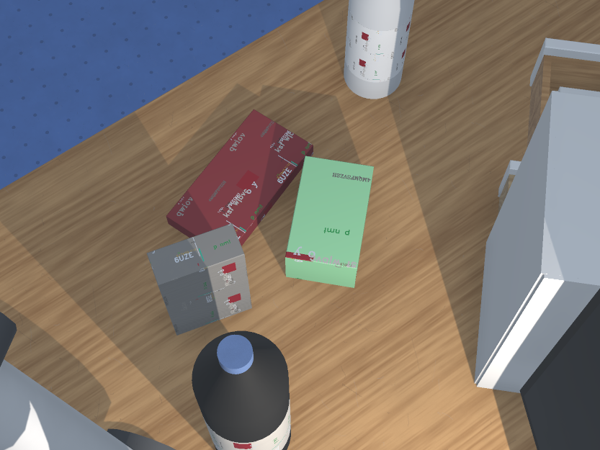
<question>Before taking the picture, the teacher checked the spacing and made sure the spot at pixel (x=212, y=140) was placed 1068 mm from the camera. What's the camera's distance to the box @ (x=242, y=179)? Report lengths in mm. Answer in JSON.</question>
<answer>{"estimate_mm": 1025}</answer>
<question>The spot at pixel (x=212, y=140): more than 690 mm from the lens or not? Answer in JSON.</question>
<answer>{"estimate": true}</answer>
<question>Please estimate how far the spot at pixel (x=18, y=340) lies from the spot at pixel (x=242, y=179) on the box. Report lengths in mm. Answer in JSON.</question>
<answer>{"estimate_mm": 274}</answer>
